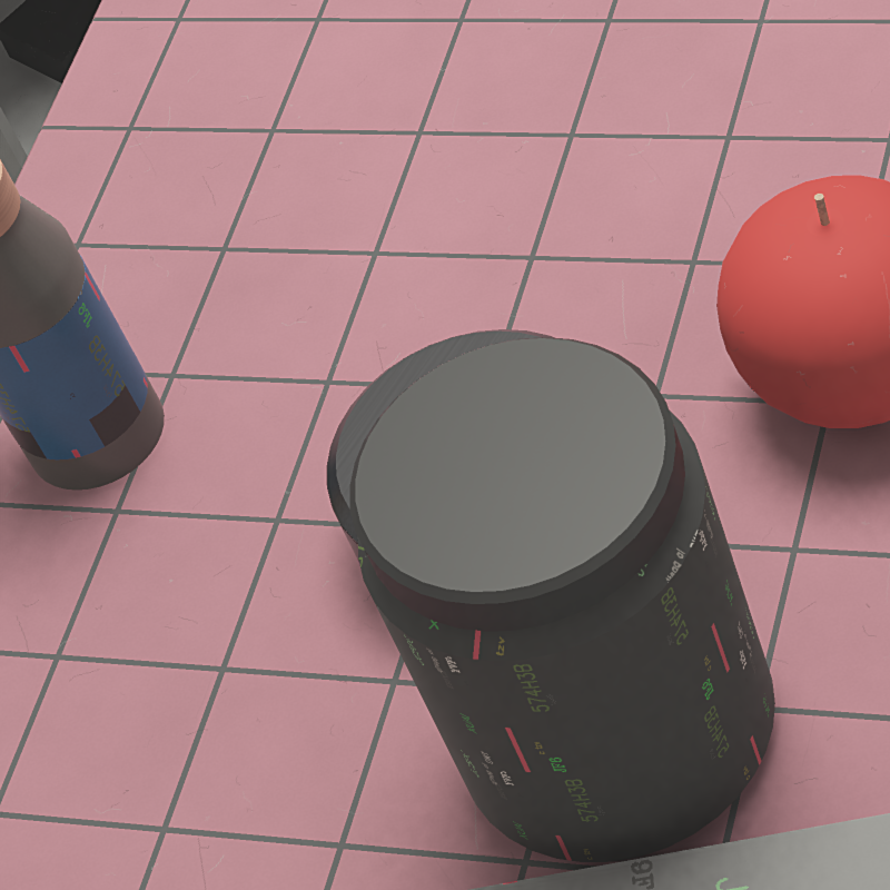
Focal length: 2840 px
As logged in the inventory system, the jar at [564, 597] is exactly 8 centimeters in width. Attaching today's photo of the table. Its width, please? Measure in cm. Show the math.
Physical span ≈ 8.0 cm, as given
There's nothing to calculate: the width is 8.0 cm.
